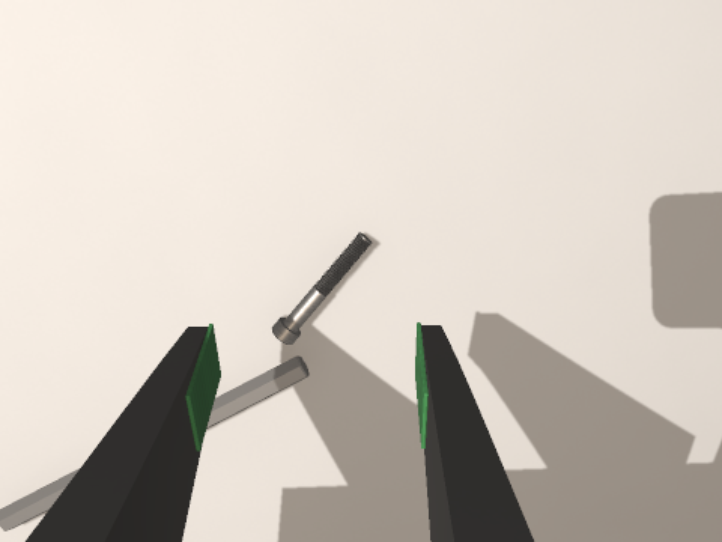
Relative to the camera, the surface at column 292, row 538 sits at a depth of 17.9 centimetres.
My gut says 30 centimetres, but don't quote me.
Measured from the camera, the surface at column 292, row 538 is 17.9 centimetres away.
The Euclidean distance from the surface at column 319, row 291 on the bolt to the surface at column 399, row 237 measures 2.2 centimetres.
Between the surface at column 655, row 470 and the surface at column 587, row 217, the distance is 7.7 centimetres.
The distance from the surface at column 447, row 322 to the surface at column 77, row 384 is 8.8 centimetres.
